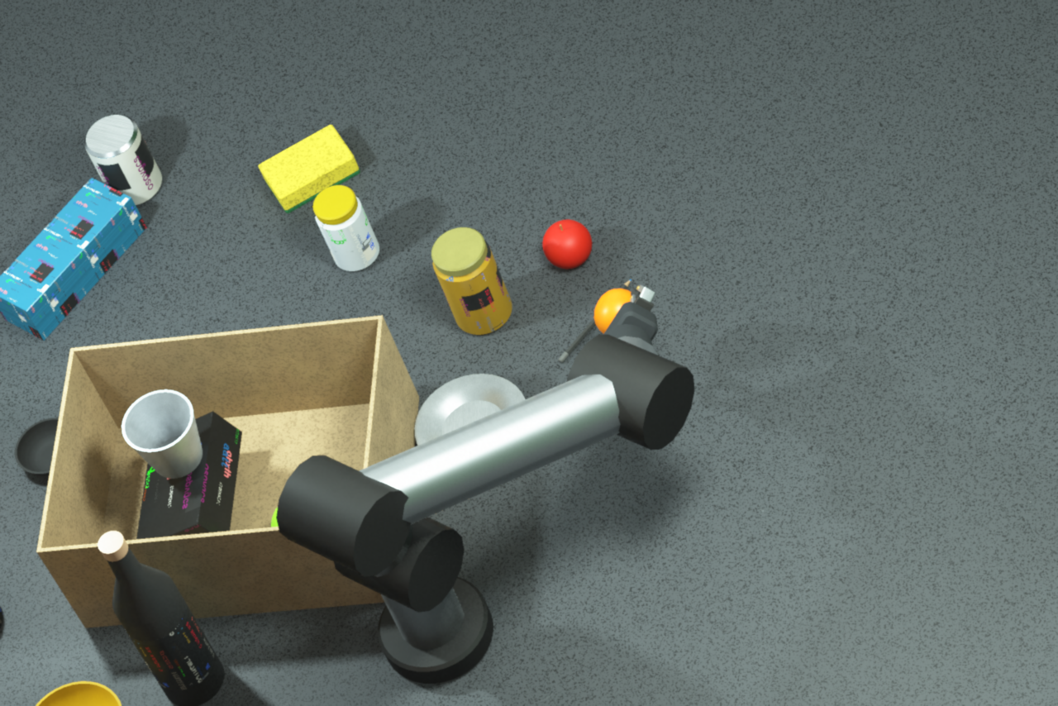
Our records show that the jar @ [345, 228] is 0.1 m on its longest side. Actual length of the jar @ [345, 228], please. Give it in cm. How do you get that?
Actual size ≈ 10.0 cm (your figure)
So the length is 10.0 cm.
